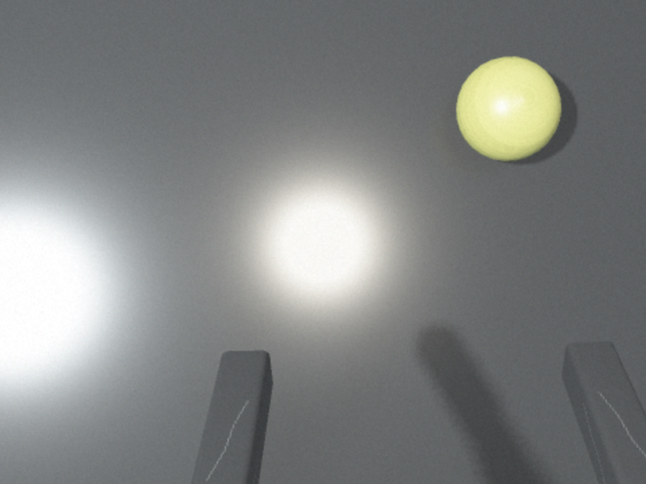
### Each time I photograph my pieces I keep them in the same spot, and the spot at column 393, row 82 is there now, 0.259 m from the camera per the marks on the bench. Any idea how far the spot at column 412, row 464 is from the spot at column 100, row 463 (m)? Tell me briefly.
0.101 m

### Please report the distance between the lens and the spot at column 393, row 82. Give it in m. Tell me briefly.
No need to estimate: it's 0.259 m.

